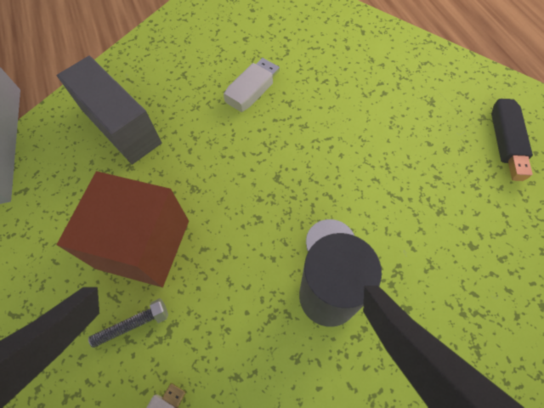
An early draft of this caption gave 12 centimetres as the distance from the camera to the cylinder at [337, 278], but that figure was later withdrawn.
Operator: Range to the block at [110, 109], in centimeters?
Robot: ~20 centimetres
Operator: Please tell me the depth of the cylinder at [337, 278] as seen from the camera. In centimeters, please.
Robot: ~14 centimetres
